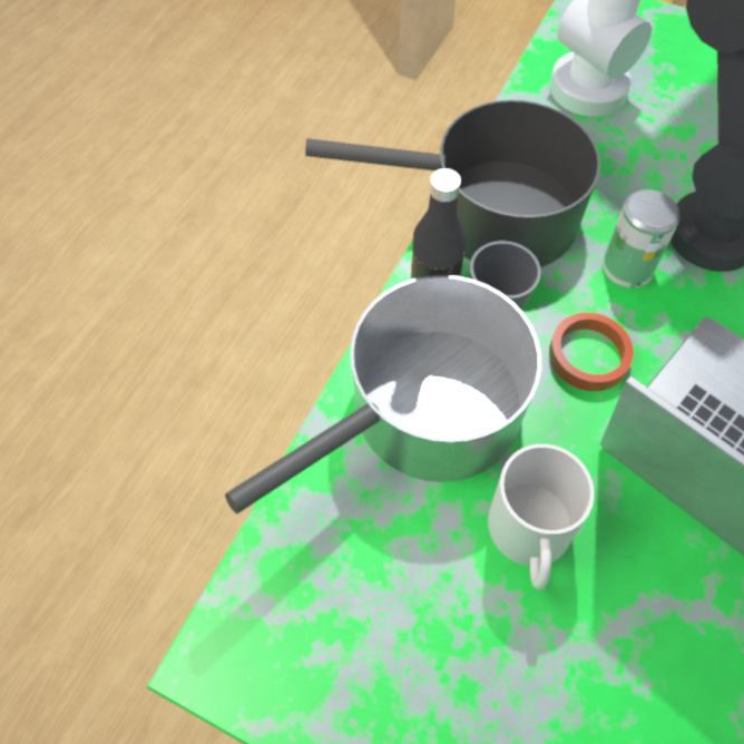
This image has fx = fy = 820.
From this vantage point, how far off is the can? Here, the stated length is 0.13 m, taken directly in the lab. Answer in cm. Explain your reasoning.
Physical size = 13.0 cm (from the question)
Endpoints: (617, 283), (660, 193)
Apparent size = √((660 − 617)² + (283 − 193)²) = 100 px
Distance from the camera = focal length × physical size ÷ apparent size = 820 × 13.0 ÷ 100 = 106.6 cm
